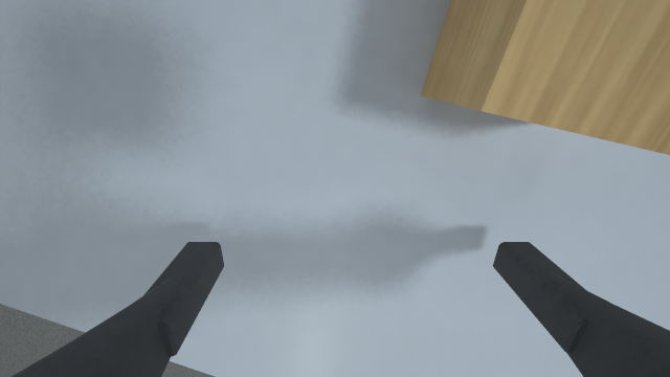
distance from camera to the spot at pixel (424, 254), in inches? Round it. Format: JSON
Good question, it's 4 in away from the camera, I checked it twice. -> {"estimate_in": 4}
